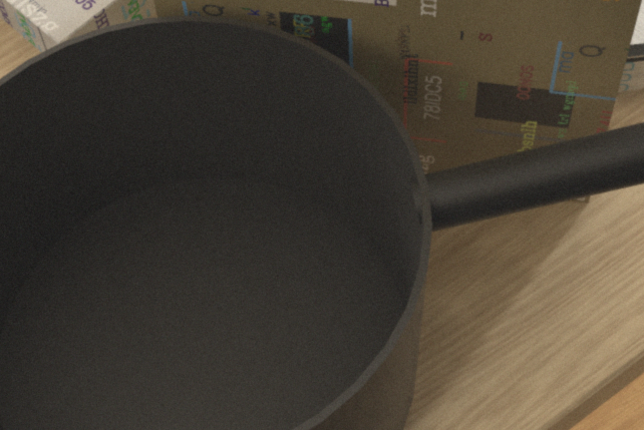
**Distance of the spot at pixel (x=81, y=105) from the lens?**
~52.7 cm

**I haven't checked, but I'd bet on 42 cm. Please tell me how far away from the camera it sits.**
~52.7 cm

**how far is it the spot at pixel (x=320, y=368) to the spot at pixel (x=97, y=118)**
~14.9 cm

